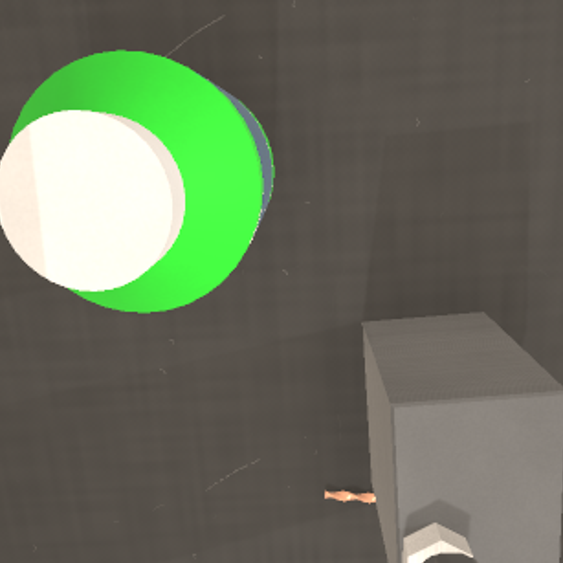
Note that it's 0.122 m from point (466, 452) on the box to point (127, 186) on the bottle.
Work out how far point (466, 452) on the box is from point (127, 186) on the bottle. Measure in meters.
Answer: 0.122 m.
